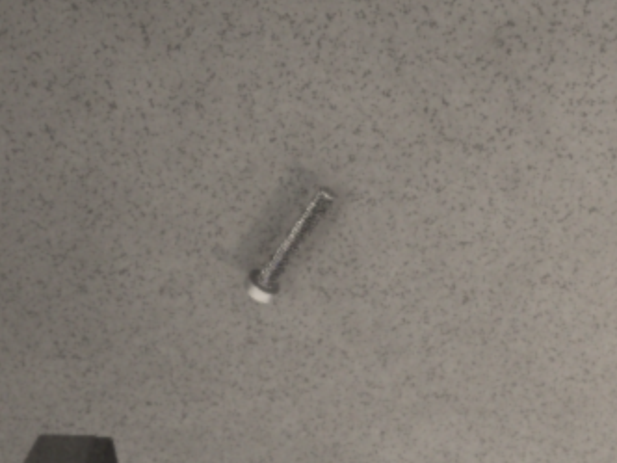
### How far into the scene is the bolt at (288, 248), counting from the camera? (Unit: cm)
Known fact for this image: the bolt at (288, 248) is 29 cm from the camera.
29 cm

